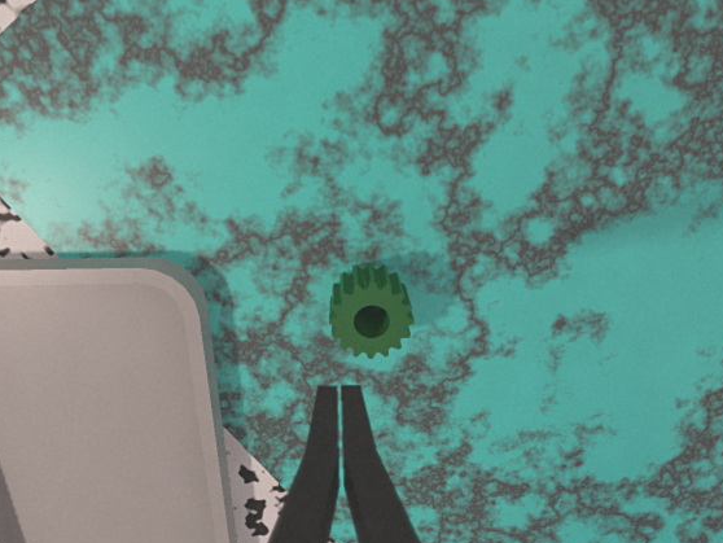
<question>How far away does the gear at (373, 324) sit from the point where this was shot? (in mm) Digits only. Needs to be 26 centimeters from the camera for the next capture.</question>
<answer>207</answer>
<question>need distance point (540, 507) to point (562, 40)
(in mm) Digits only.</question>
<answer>214</answer>
